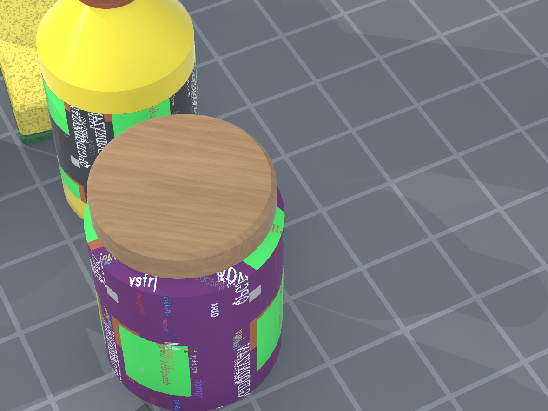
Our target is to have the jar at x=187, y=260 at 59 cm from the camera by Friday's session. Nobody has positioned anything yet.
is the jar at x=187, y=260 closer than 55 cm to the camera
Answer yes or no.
yes

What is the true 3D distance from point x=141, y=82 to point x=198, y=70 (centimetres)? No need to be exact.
approx. 14 cm

